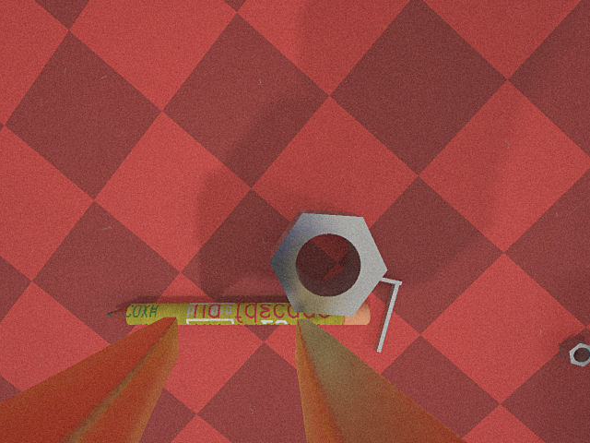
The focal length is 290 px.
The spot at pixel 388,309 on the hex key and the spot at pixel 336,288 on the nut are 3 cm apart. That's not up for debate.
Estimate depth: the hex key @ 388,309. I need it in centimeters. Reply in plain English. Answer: The camera is 13.1 cm from the hex key @ 388,309.
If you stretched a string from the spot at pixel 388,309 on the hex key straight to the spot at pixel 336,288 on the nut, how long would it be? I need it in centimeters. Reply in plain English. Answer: The stated value is 3 cm.
